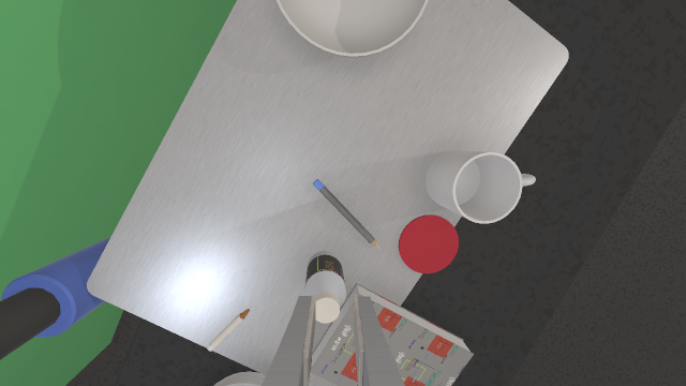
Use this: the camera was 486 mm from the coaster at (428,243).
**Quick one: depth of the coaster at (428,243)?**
486 mm

